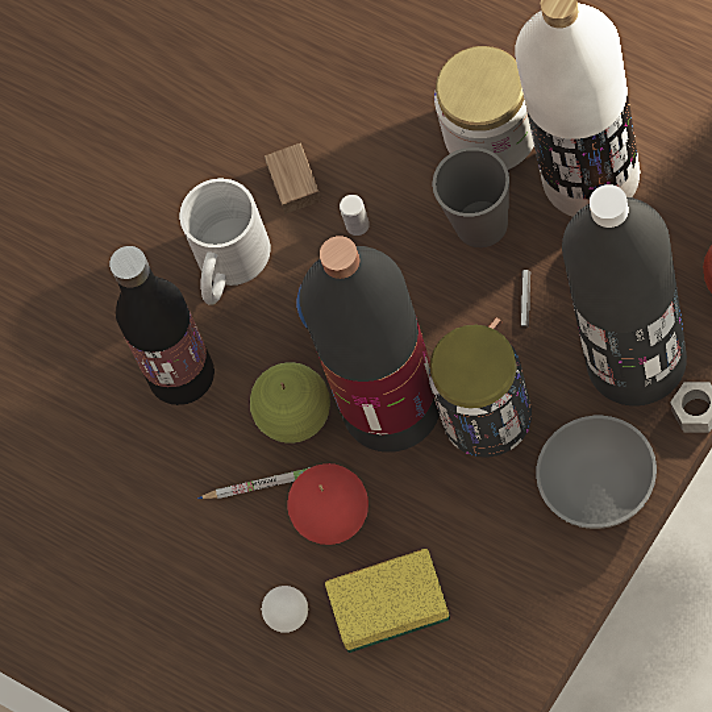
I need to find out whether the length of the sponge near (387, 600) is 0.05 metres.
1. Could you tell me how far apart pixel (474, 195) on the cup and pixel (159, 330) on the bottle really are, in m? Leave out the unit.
0.34
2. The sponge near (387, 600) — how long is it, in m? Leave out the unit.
0.09
